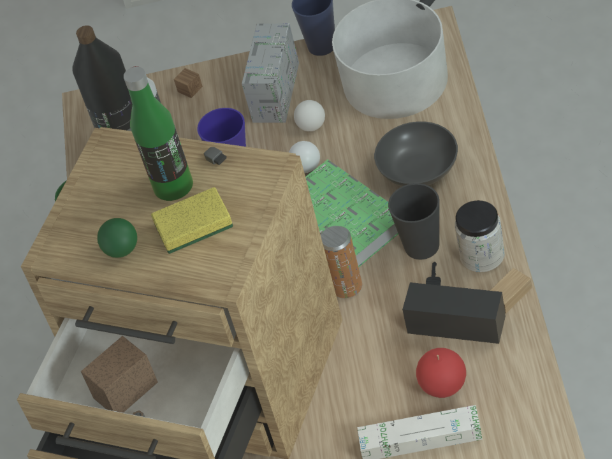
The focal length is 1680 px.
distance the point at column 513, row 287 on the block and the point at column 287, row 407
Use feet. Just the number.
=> 1.4
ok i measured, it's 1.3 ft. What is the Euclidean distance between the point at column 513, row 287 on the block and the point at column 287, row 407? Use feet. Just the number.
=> 1.3
